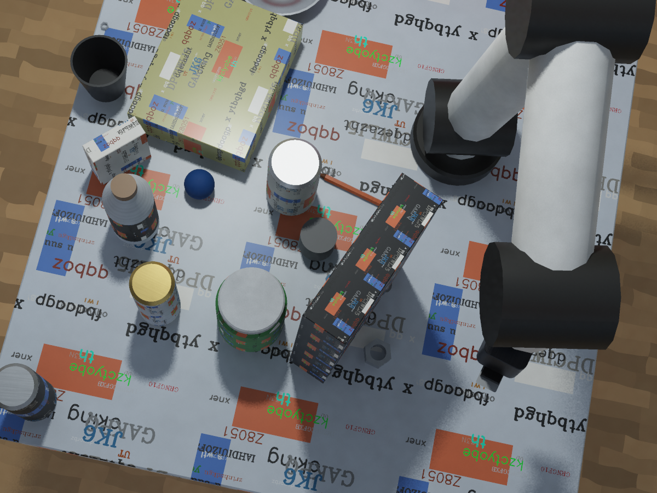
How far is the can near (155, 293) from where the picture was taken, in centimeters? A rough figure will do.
124
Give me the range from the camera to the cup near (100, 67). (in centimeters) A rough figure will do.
144
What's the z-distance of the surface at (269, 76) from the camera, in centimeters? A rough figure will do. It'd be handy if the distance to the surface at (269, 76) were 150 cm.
140
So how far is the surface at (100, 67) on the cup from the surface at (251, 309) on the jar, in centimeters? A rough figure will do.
42
